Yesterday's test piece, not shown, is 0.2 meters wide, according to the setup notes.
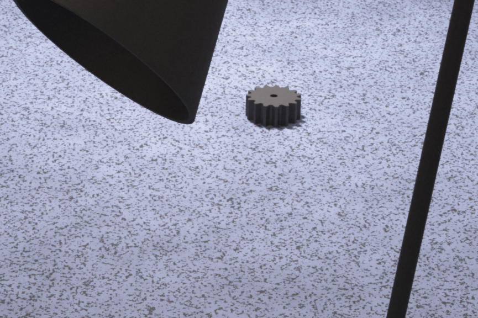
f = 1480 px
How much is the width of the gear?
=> 0.05 meters
